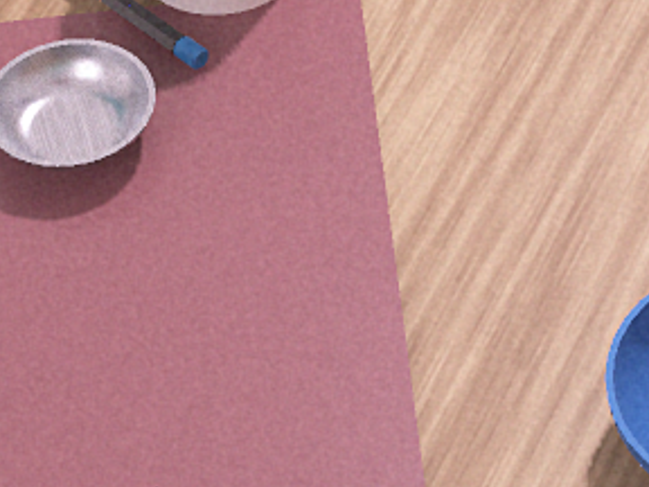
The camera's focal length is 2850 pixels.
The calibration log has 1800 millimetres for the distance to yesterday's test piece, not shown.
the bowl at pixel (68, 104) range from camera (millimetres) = 1299
